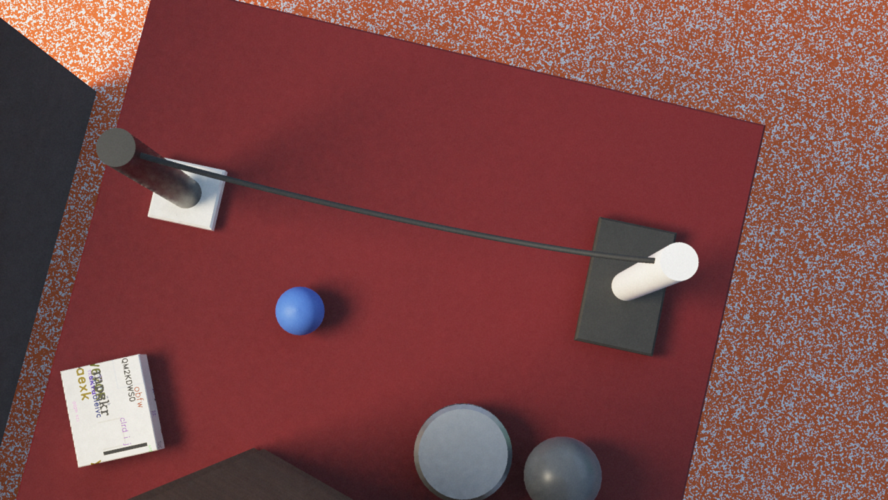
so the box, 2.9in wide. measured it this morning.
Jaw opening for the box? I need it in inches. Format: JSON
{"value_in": 2.9}
